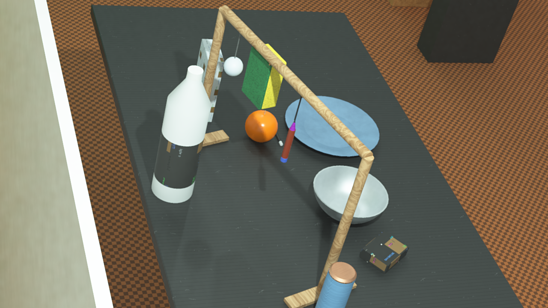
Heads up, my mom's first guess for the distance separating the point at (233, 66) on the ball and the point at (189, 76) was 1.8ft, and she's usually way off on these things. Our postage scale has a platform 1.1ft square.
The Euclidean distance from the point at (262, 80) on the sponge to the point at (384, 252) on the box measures 1.5ft.
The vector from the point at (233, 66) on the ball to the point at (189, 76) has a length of 0.5ft.
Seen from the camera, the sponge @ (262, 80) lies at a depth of 6.5ft.
